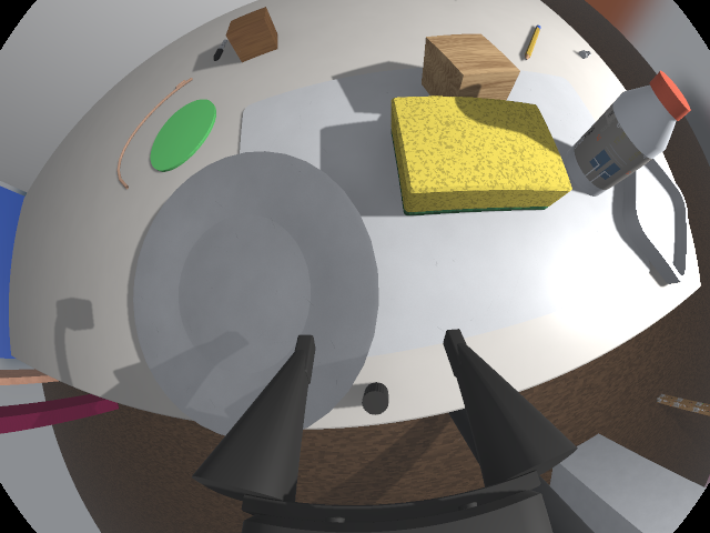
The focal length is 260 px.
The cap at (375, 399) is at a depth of 13 cm.
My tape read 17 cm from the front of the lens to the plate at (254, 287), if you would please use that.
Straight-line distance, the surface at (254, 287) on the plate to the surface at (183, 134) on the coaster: 20 cm.
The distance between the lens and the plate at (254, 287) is 17 cm.
